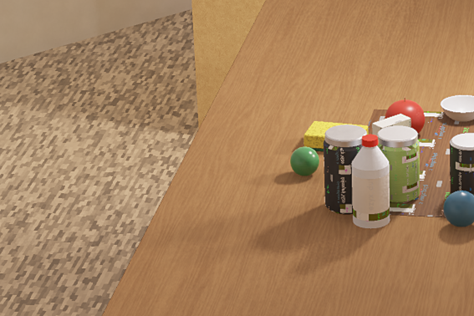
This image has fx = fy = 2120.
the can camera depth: 4 m
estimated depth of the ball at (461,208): 3.8 m
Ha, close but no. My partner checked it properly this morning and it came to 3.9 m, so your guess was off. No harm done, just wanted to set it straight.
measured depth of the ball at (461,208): 3.9 m
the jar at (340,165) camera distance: 4 m
